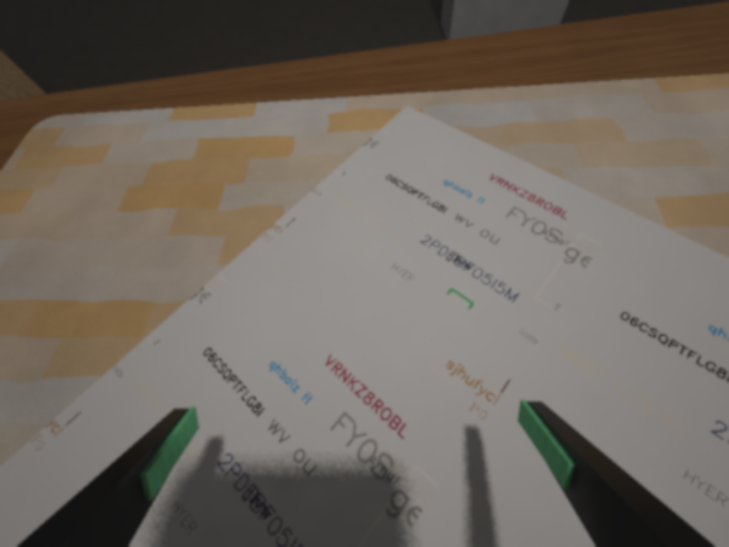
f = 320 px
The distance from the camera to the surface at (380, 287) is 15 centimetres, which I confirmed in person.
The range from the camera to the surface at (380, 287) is 15 centimetres.
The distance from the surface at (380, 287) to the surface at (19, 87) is 129 centimetres.
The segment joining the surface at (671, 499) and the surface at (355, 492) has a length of 11 centimetres.
